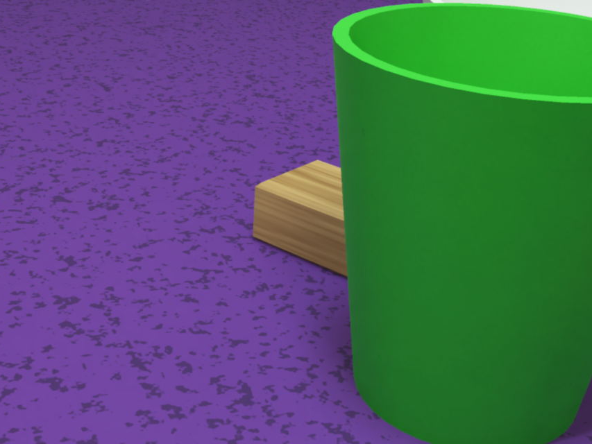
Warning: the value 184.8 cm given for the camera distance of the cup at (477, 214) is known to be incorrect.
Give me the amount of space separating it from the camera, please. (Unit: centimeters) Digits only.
16.3
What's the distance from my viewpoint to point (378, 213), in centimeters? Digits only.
17.6
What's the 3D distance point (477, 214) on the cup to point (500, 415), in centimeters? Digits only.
4.5
